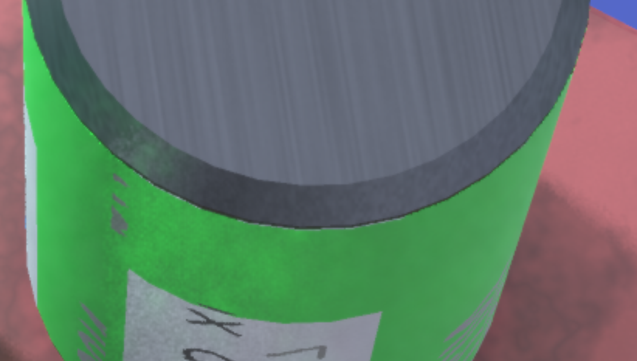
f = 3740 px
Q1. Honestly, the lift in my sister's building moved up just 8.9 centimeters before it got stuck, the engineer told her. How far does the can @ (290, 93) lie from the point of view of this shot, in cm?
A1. 47.3

